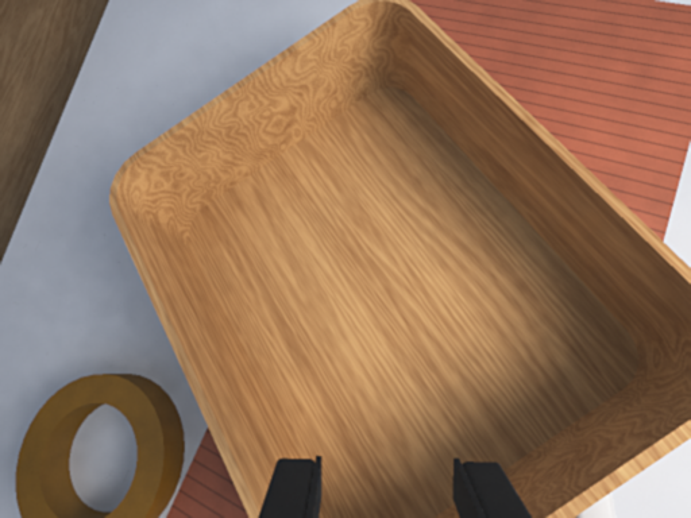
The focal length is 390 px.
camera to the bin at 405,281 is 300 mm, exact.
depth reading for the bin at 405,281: 300 mm
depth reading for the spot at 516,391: 265 mm
